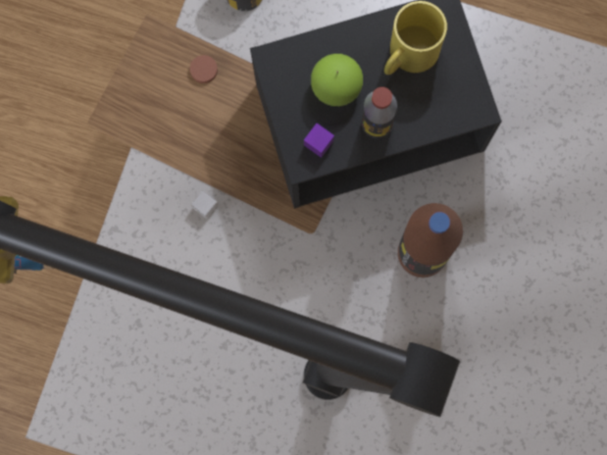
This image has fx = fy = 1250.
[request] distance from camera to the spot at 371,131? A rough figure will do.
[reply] 2 meters.
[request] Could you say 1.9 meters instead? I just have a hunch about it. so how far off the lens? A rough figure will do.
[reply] 2 meters.
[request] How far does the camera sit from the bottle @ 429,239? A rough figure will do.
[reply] 1.9 meters.
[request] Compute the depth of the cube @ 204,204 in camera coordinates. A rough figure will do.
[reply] 2.2 meters.
